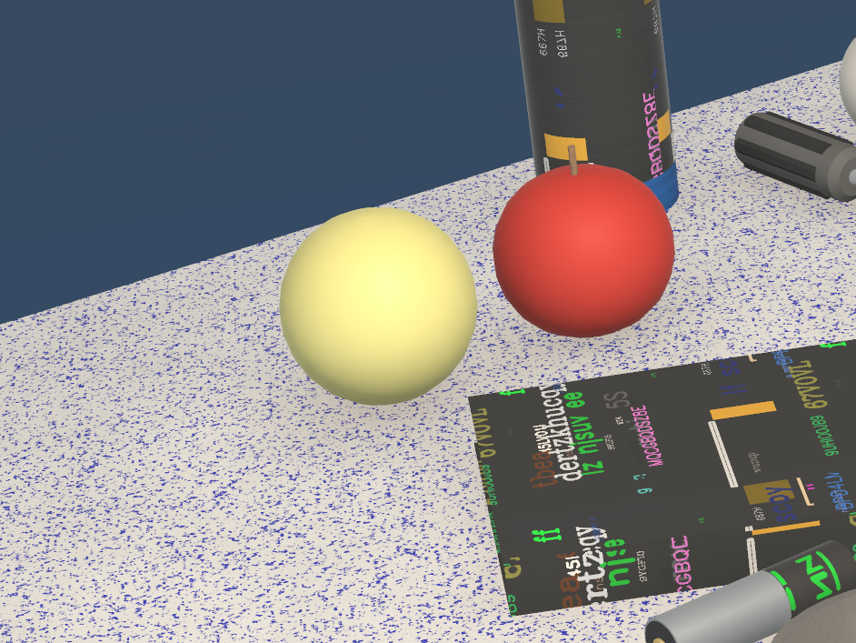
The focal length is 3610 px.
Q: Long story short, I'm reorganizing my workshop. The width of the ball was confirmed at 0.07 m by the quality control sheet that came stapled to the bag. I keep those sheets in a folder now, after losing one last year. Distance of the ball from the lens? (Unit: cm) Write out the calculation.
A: True span ≈ 7.0 cm (as stated)
Opposite edges: (280, 306), (477, 306)
Span in pixels = 477 - 280 = 197 px
Distance = focal length × true span / span in pixels = 3610 × 7.0 / 197 = 128.3 cm
